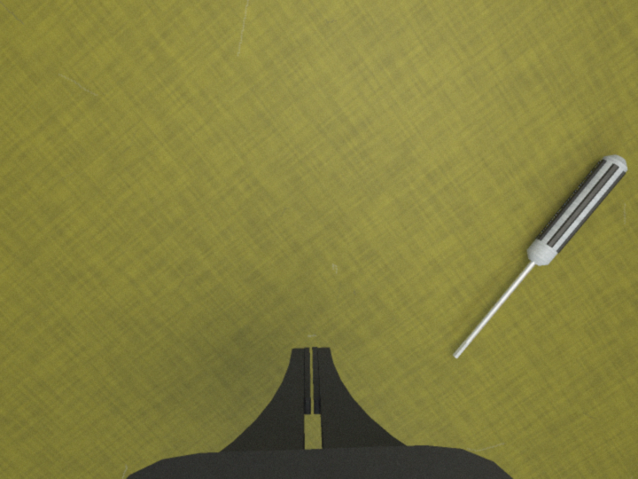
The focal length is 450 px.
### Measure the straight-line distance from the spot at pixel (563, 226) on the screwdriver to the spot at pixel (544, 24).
Roughly 9.2 centimeters.

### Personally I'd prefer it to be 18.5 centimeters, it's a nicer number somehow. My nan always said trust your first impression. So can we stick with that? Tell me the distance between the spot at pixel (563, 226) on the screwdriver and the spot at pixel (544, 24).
Roughly 9.2 centimeters.

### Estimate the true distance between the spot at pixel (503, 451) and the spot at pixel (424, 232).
Roughly 13.7 centimeters.

